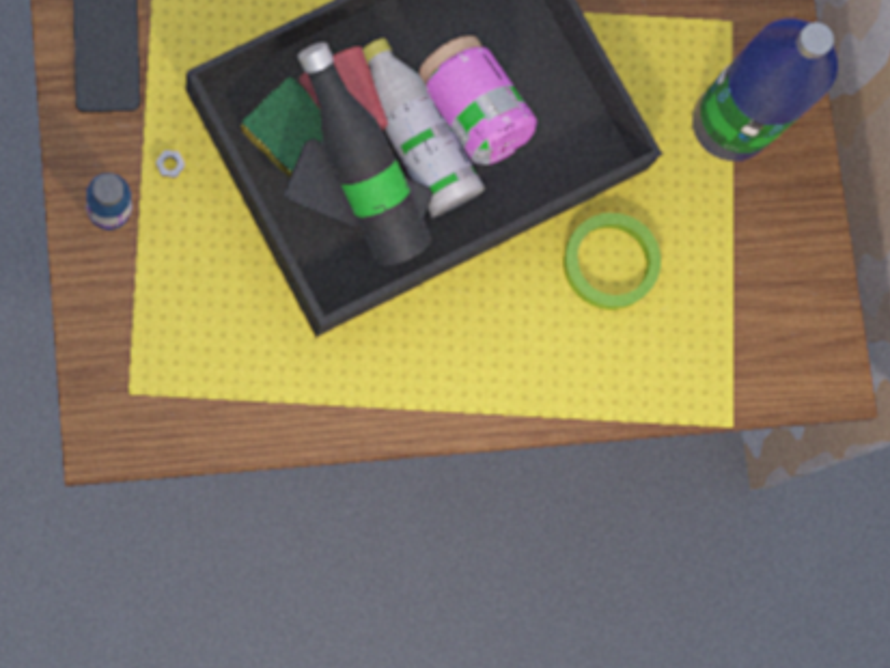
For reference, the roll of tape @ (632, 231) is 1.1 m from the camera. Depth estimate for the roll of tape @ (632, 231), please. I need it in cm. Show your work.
Depth = 110.0 cm, as given
There's nothing to calculate: the depth is 110.0 cm.
